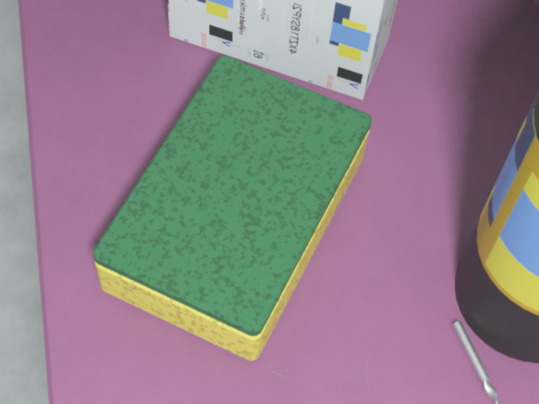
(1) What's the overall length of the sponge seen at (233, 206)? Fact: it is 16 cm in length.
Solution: According to the information above, 16 cm.
